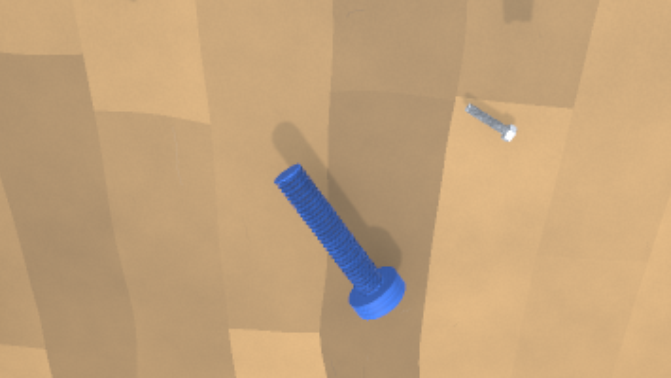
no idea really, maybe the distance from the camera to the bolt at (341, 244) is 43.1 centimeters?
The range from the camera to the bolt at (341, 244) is 17.3 centimeters.
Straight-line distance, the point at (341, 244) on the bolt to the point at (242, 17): 7.3 centimeters.
